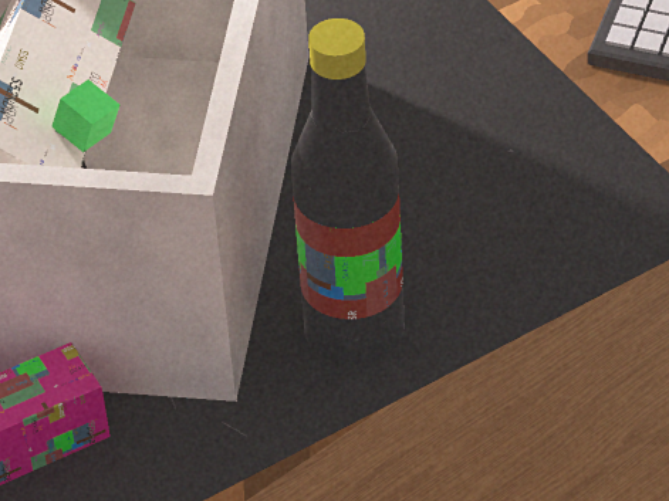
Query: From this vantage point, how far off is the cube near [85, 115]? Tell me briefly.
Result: Close to 157 centimeters.
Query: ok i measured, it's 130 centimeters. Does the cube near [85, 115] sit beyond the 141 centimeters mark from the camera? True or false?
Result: False
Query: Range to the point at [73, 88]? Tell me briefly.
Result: Depth: 135 centimeters.
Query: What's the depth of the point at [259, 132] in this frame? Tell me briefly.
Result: That's 134 centimeters.
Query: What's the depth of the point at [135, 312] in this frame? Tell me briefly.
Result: The depth is 128 centimeters.
